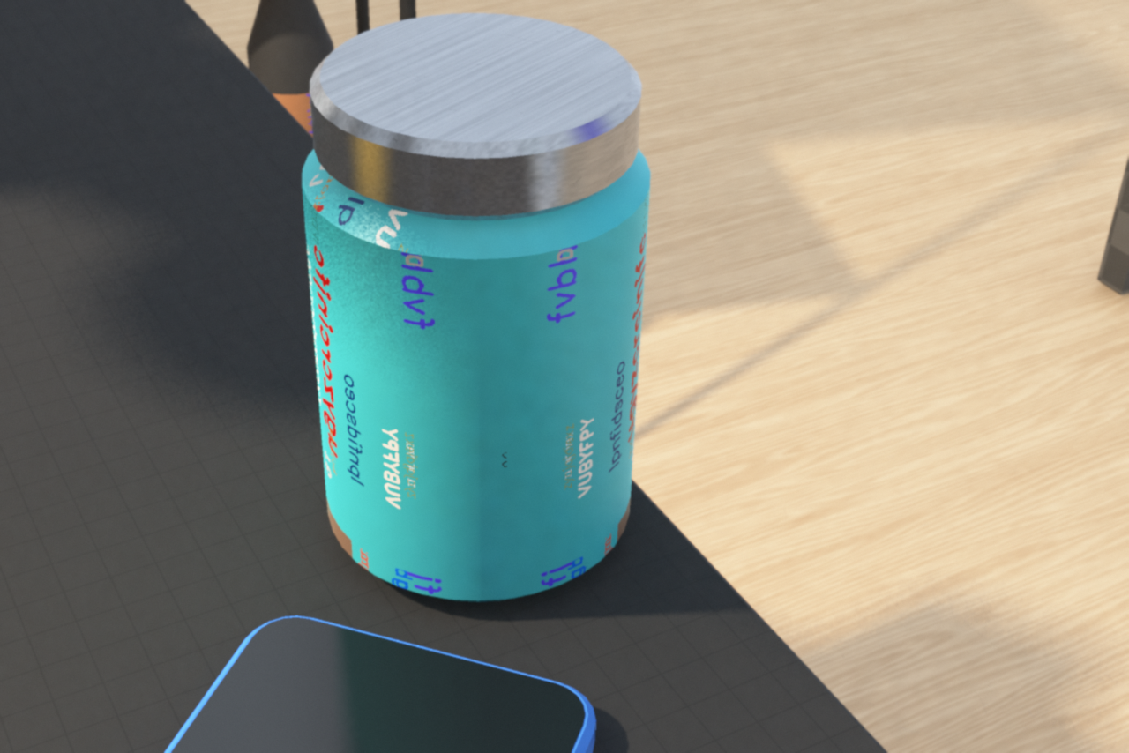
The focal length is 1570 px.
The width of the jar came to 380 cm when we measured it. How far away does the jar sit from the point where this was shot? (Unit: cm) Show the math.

380 cm can't be right, so I'll go by the picture.
Real size ≈ 6.3 cm
Edge pixels: (311, 307), (641, 307)
Size in pixels = 641 - 311 = 330 px
Distance from the camera = focal length × real size / size in pixels = 1570 × 6.3 / 330 = 30.0 cm
